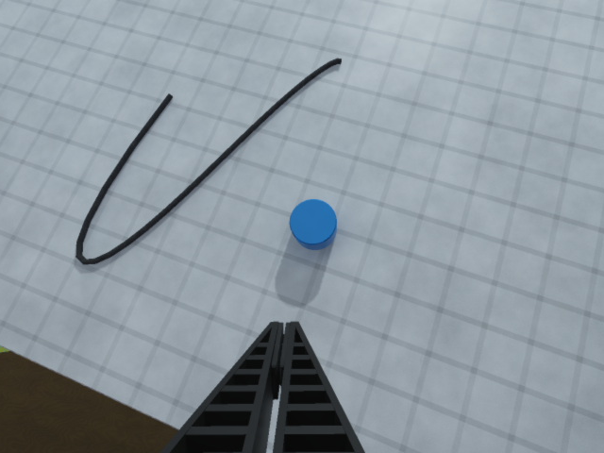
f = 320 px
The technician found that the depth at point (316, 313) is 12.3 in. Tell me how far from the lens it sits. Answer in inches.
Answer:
12.3
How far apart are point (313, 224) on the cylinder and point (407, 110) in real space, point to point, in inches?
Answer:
6.9
